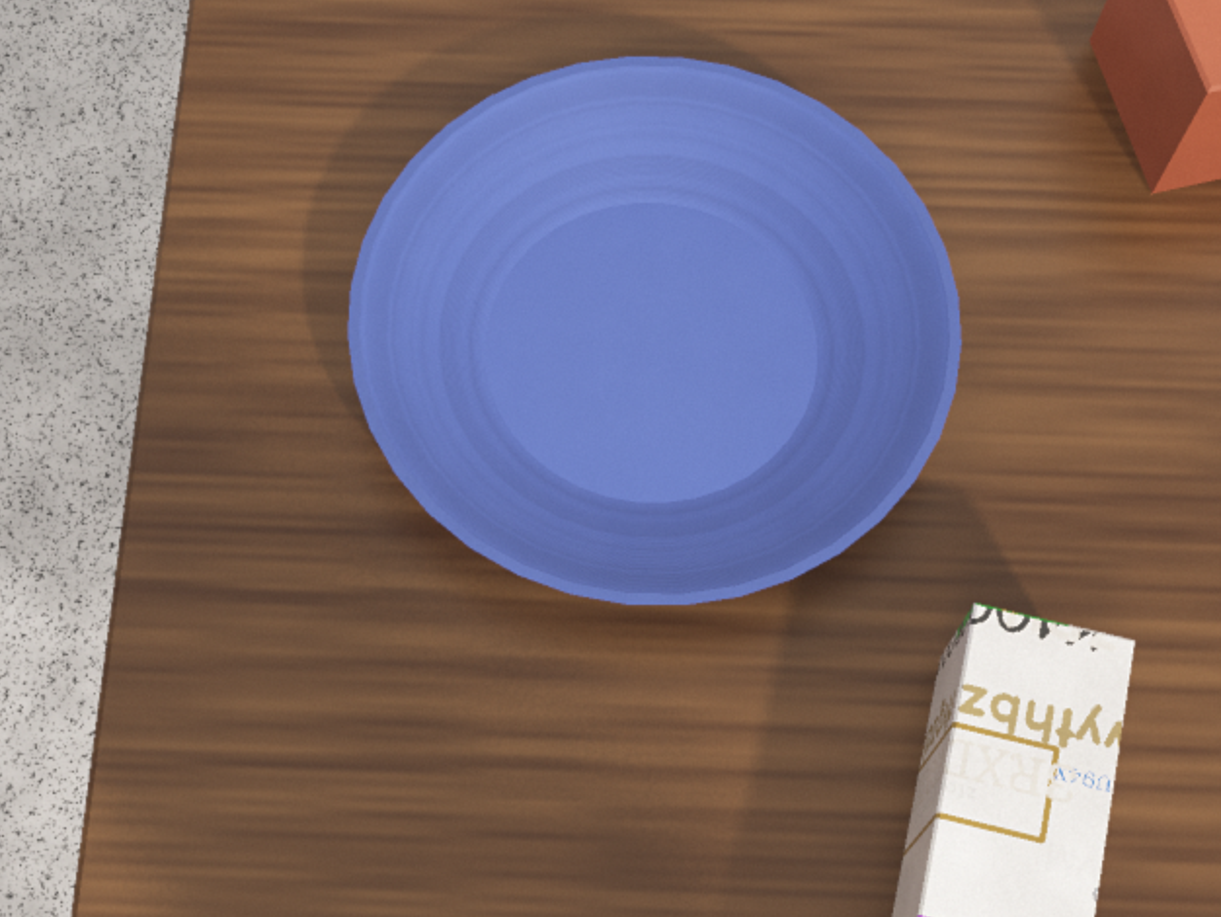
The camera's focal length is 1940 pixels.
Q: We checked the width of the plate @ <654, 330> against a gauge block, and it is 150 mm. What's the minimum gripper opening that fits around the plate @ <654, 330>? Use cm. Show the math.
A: Real size ≈ 15.0 cm, as given
There's nothing to calculate: the width is 15.0 cm.
